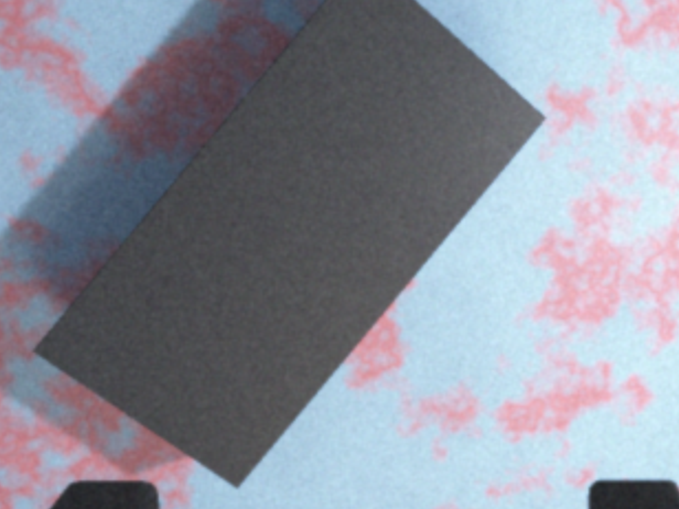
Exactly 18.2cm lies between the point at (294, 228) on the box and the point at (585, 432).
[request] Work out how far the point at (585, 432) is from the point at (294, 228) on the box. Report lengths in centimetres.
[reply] 18.2
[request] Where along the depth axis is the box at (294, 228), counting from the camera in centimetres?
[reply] 32.4
